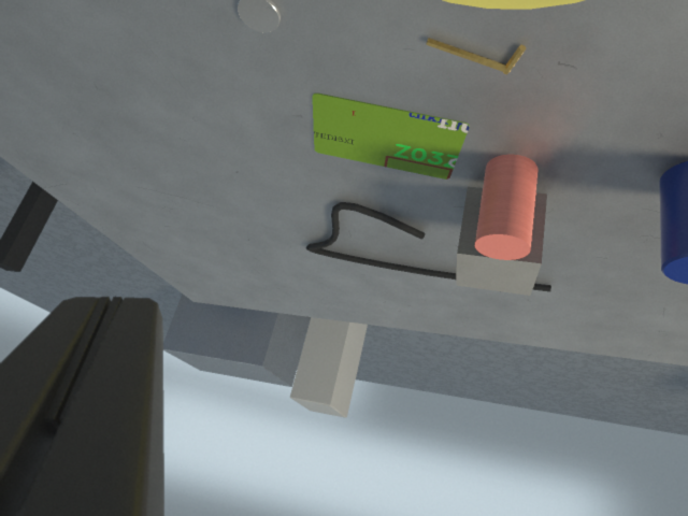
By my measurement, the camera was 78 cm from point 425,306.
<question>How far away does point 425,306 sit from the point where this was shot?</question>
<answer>78 cm from the camera.</answer>
